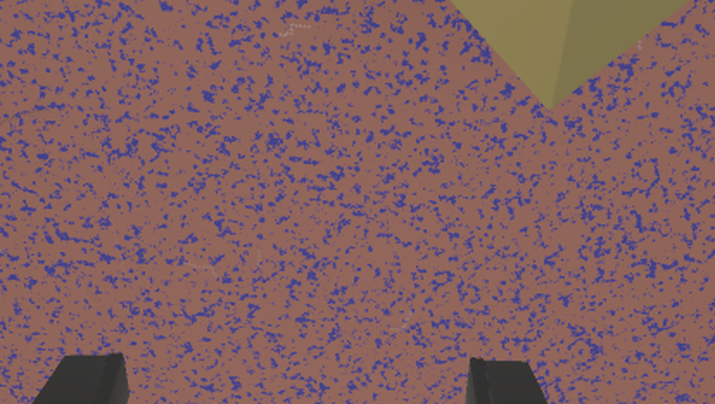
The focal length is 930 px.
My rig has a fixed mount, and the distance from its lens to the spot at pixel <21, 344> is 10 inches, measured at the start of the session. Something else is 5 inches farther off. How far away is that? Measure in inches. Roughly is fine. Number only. 15
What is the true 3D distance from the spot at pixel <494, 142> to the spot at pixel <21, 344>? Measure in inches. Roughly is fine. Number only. 5
